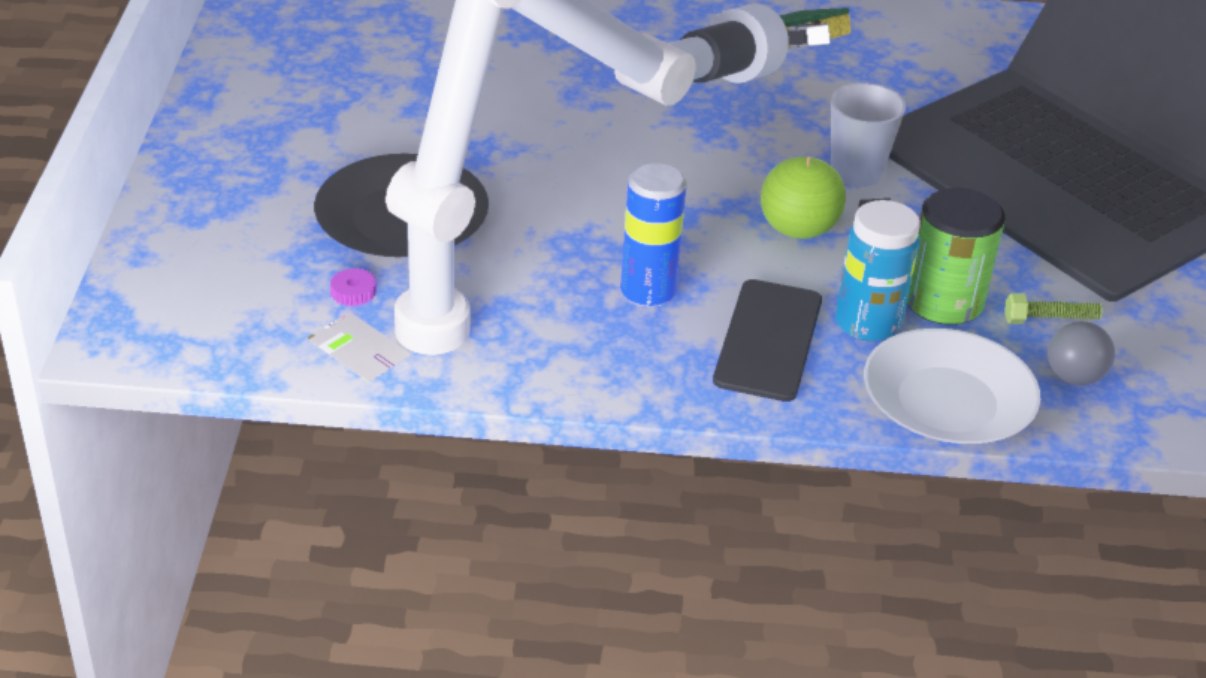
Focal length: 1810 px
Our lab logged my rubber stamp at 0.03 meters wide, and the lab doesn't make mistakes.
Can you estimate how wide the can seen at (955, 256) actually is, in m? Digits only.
0.07

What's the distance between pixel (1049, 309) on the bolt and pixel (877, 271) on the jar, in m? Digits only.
0.19

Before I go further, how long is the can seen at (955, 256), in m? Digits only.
0.13

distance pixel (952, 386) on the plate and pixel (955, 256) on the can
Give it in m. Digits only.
0.12

